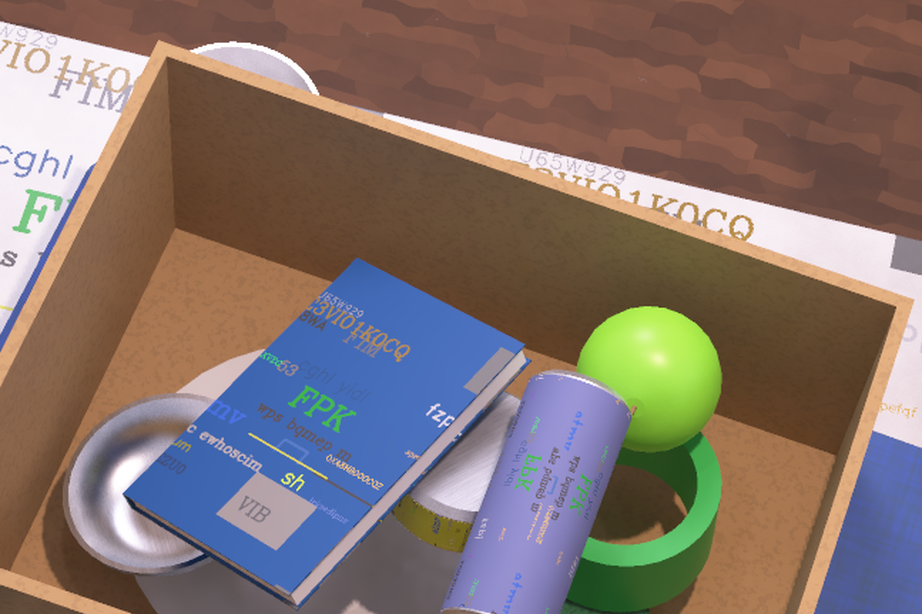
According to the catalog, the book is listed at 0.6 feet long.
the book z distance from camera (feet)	4.7
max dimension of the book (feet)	0.6
